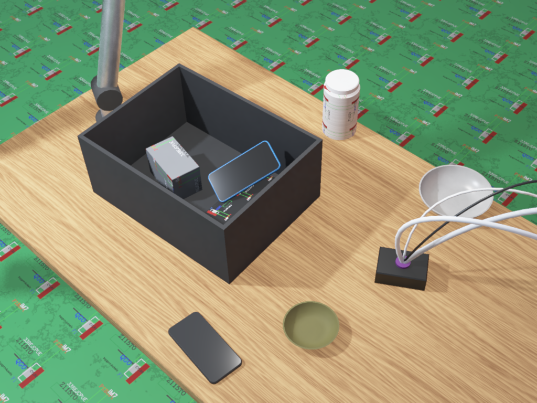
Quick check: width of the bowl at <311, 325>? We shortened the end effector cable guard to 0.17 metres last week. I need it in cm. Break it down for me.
Depth ≈ 141.1 cm
Edge pixels: (282, 325), (339, 325)
Apparent span = 339 - 282 = 57 px
Focal length ≈ 760 px
Physical span = depth · apparent span / focal length = 141.1 · 57 / 760 = 10.6 cm
